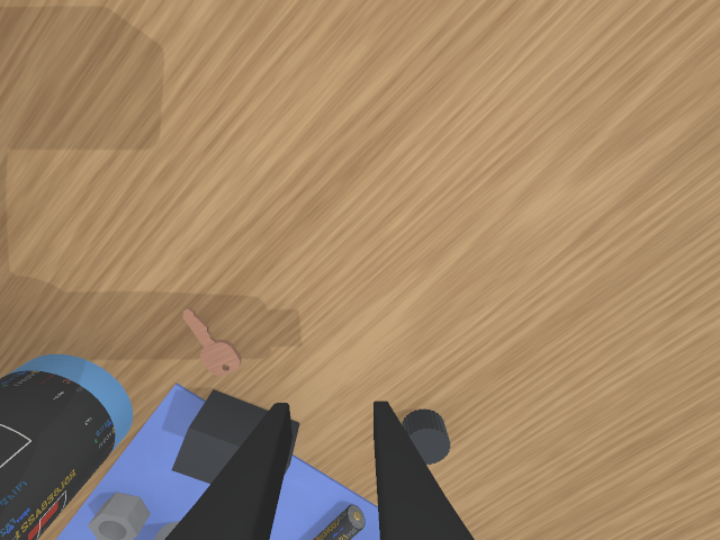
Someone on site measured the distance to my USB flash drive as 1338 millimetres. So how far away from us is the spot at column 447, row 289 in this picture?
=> 169 millimetres
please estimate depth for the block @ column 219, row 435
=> 165 millimetres
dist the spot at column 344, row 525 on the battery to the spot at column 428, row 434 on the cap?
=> 83 millimetres
